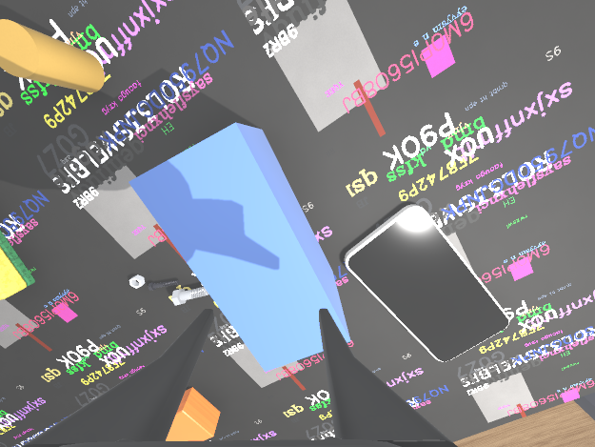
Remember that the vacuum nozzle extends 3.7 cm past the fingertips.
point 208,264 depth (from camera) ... 11.7 cm
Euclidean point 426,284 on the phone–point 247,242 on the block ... 16.2 cm
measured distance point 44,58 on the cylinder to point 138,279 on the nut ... 15.5 cm
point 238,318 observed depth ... 12.8 cm
